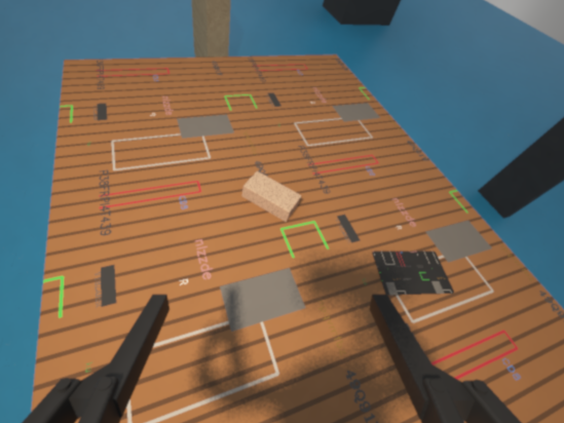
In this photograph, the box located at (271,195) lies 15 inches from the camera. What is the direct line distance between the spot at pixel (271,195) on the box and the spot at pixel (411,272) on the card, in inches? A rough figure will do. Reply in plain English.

8 inches

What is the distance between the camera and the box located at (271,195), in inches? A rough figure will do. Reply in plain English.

The stated value is 15 inches.

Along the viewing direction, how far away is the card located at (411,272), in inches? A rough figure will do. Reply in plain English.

Depth: 15 inches.

